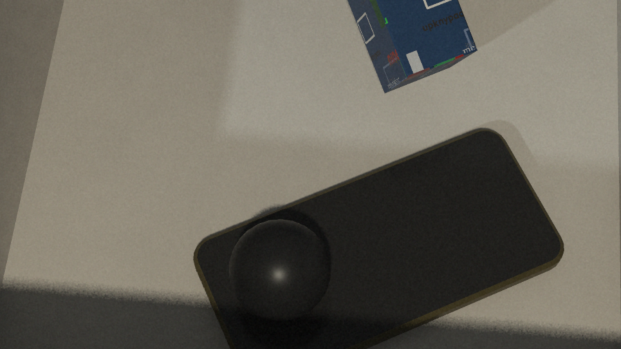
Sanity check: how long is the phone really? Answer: 155 millimeters
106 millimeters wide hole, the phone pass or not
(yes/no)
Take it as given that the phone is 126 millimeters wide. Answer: no
